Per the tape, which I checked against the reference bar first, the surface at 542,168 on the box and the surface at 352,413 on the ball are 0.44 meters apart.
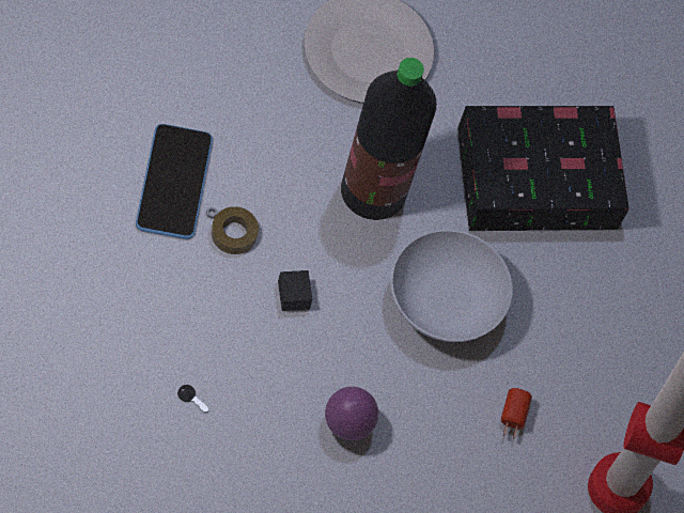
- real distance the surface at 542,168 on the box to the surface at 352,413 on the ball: 0.44 meters
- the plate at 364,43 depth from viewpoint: 2.95 meters
